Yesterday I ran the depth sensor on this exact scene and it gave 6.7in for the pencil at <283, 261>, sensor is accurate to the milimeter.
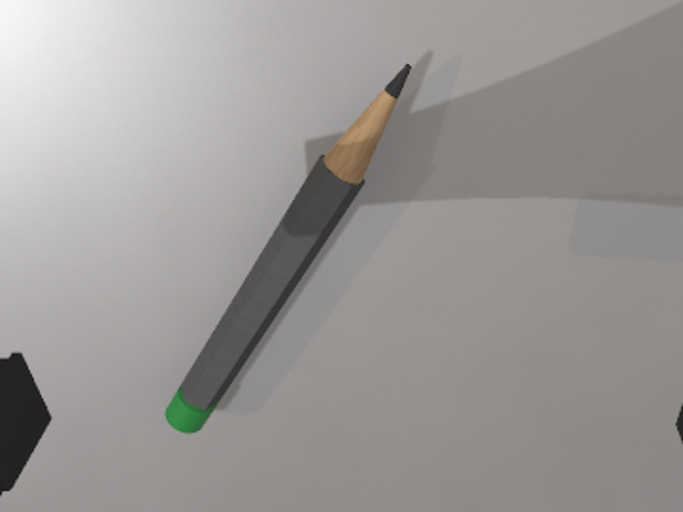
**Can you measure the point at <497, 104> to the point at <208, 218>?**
It comes to 2.9in.

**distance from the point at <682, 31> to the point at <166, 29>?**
Straight line: 4.2in.

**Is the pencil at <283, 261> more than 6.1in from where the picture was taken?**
yes

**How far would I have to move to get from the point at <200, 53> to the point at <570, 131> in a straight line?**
It comes to 3.2in.

